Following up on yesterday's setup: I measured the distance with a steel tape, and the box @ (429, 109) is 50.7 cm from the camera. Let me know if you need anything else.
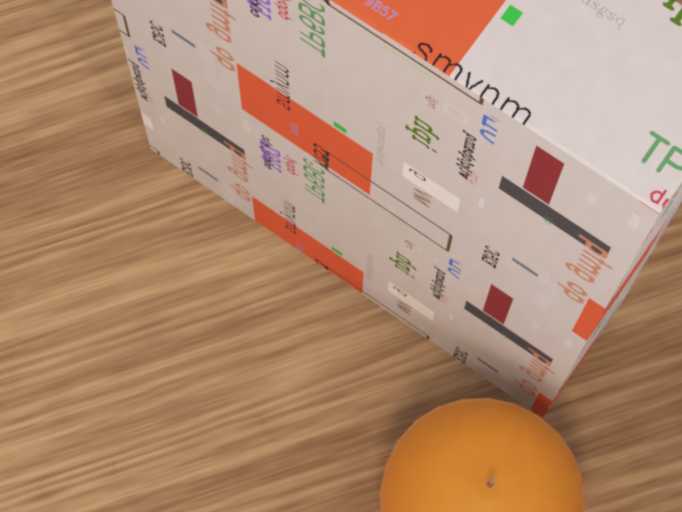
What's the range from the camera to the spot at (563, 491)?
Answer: Approximately 64.7 cm
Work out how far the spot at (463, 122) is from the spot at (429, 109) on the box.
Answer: Approximately 1.2 cm
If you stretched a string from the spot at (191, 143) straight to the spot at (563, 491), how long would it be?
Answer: Approximately 19.3 cm
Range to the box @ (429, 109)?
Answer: 50.7 cm
